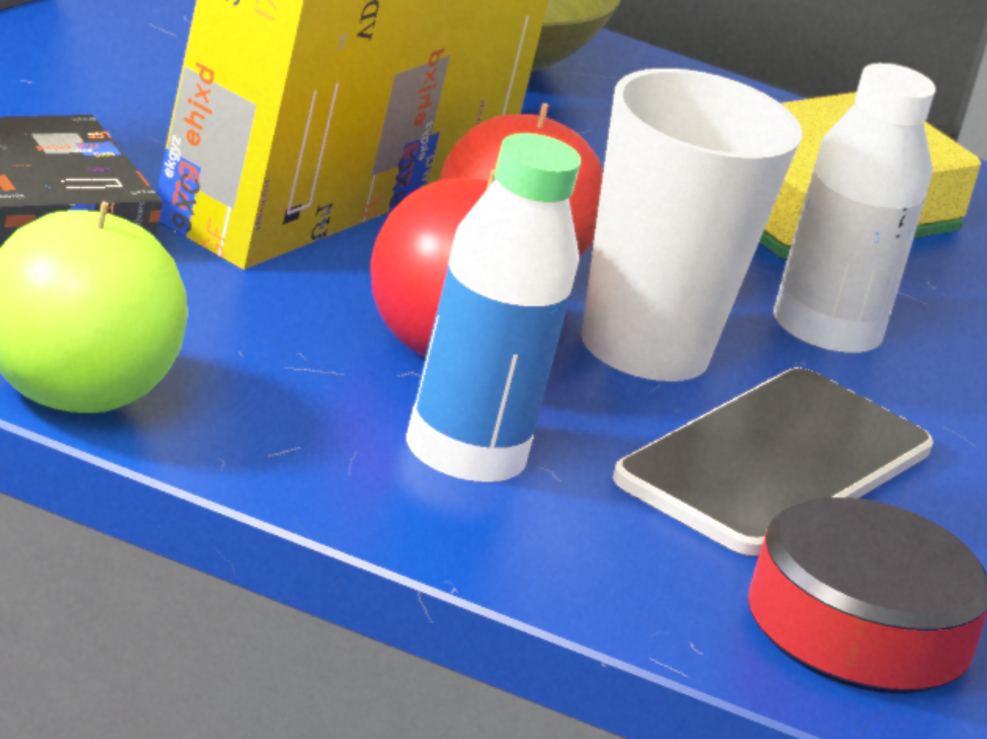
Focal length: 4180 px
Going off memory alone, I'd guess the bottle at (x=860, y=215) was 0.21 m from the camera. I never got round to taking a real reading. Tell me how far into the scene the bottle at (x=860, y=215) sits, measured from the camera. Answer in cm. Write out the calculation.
Actual span ≈ 12.3 cm
Endpoints: (822, 347), (902, 68)
Span in the image = √((902 - 822)² + (347 - 68)²) = 290 px
Depth = focal length × actual span / span in the image = 4180 × 12.3 / 290 = 177.3 cm
